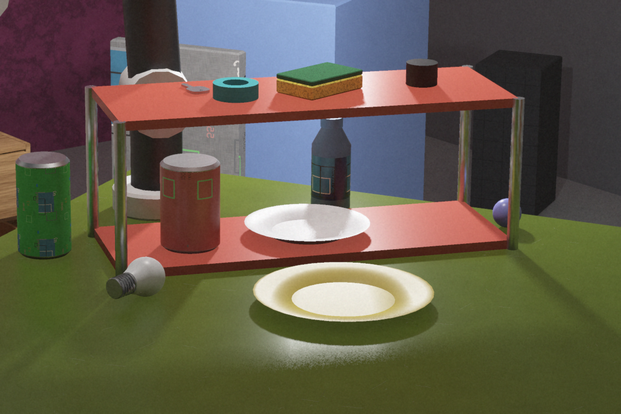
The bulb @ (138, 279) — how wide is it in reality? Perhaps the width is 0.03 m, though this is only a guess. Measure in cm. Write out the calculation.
Distance ≈ 240.8 cm
Edges: (134, 260), (136, 294)
Size in the image = sqrt((136 - 134)^2 + (294 - 260)^2) = 34 px
Focal length ≈ 2080 px
True size = distance * size in the image / focal length = 240.8 * 34 / 2080 = 3.9 cm
